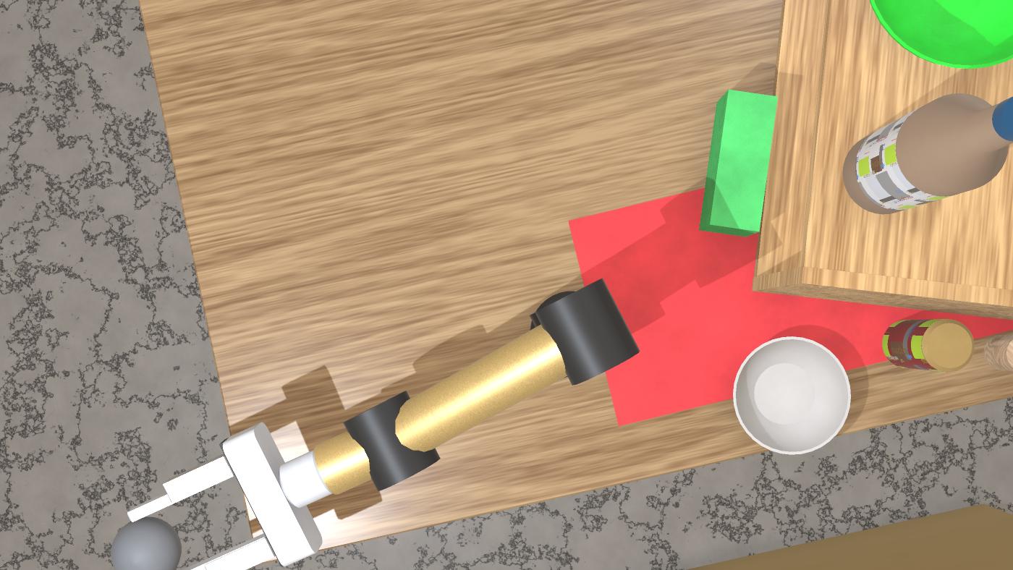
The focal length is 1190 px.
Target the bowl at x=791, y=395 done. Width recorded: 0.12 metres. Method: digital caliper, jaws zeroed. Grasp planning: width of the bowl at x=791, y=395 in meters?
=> I'll go with the given 0.12 metres.
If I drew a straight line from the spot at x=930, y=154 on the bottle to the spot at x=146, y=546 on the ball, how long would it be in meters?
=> 0.762 metres
